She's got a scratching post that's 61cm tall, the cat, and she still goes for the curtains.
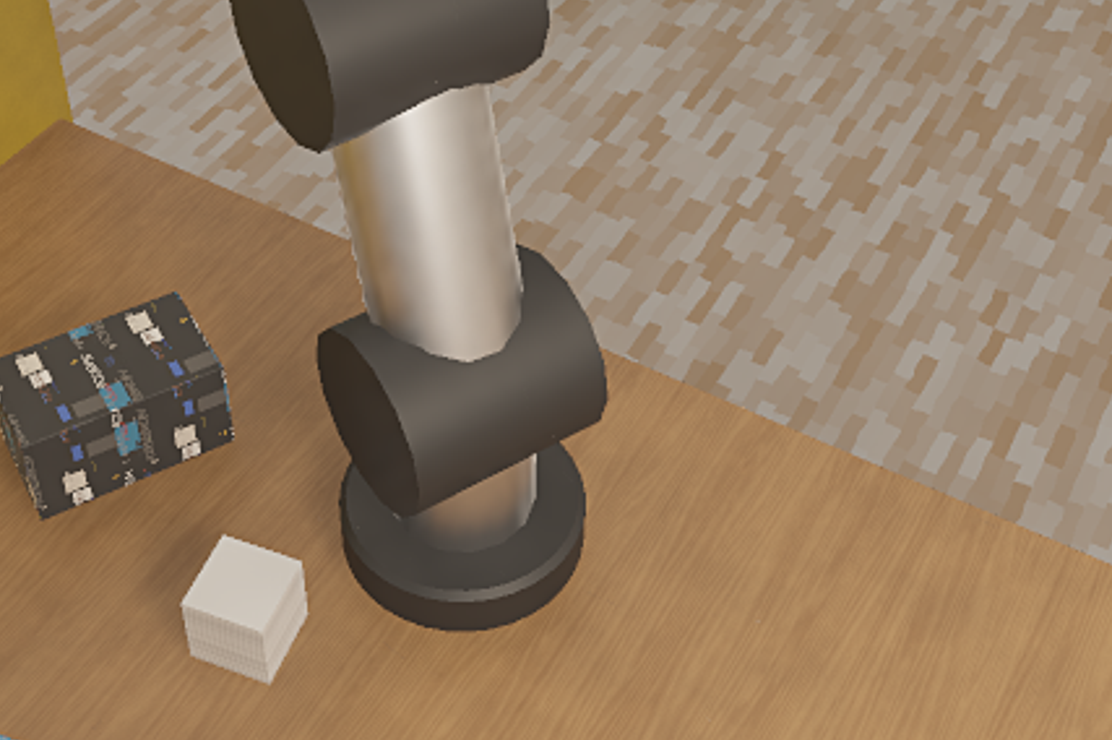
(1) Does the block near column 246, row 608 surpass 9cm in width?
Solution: No.
